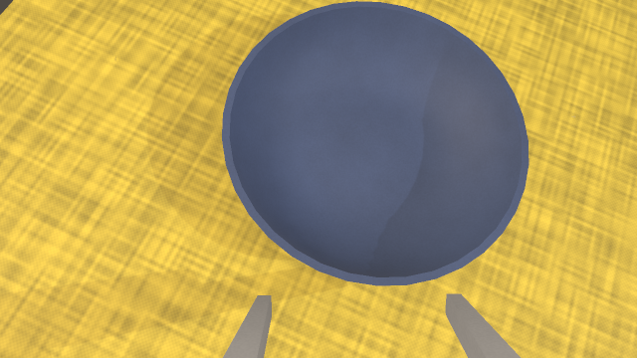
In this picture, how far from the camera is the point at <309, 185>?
Roughly 18.8 centimetres.
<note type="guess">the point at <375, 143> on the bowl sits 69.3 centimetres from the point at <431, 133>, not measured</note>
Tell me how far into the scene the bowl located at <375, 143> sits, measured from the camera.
Roughly 19.7 centimetres.
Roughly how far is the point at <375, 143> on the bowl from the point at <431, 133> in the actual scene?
Roughly 2.8 centimetres.
